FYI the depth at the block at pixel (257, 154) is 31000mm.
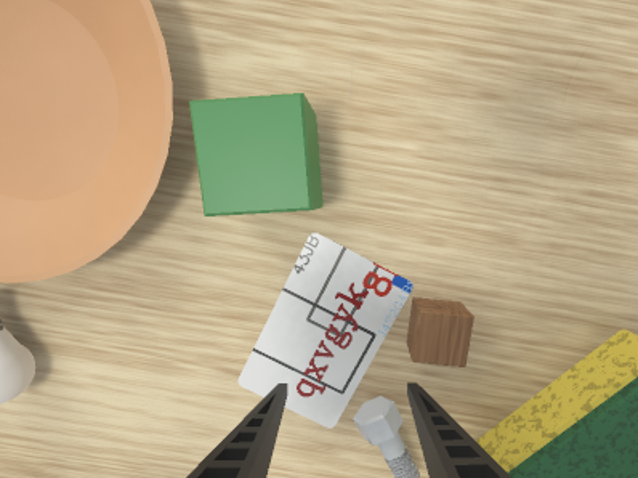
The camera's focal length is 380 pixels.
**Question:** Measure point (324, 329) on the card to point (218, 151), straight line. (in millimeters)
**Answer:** 93mm

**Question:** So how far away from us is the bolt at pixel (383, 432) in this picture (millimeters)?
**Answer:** 164mm

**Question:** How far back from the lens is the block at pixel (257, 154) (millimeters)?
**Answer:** 31000mm can't be right. It looks like about 137mm.

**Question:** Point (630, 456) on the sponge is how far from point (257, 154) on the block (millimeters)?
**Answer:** 187mm

